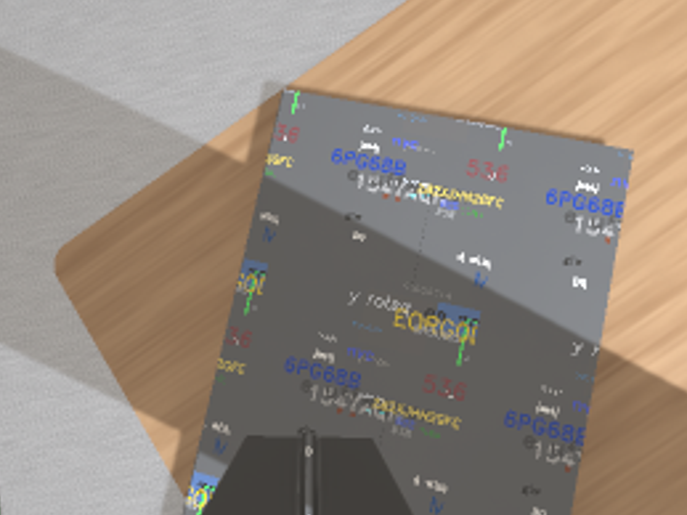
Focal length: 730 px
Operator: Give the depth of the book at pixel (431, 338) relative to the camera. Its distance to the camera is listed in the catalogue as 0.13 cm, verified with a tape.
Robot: About 32.3 cm, going by the photo. Is 0.13 cm a typo?
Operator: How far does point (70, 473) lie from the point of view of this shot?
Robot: 34.7 cm
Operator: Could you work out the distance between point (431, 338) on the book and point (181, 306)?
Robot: 11.8 cm
